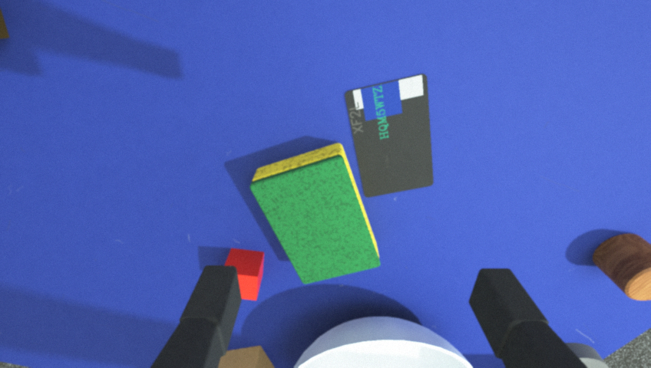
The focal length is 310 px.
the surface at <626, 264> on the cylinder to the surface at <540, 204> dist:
8.2 cm.
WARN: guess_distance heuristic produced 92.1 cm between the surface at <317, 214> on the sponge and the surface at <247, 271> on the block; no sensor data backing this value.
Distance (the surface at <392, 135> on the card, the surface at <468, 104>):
5.4 cm.
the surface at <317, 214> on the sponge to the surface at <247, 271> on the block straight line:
8.4 cm.
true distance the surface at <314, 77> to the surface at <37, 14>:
16.7 cm.
